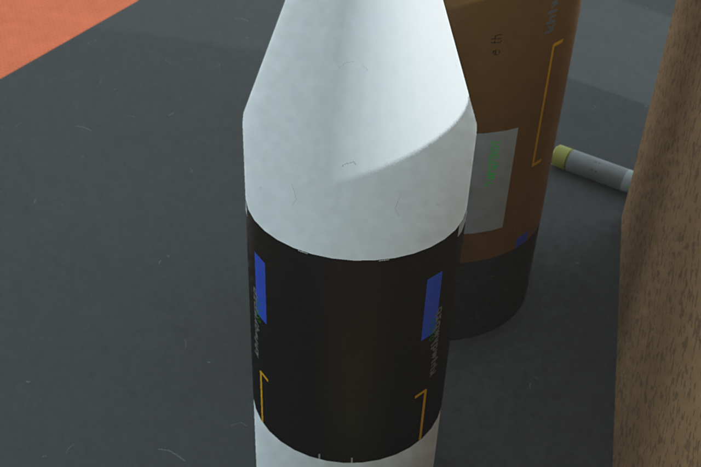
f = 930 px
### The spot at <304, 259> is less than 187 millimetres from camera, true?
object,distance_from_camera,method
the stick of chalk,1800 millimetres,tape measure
No

